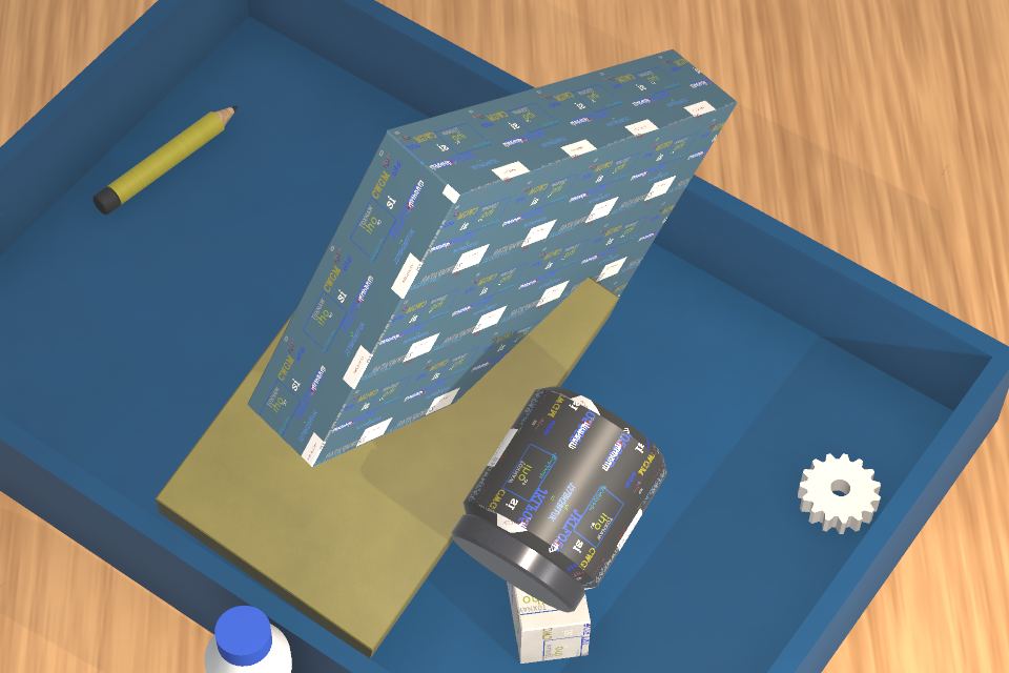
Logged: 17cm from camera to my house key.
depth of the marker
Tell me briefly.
About 156cm from the camera.
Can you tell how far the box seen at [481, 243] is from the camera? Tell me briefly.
I'd estimate 122cm.
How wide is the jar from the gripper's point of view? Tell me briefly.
9cm wide.
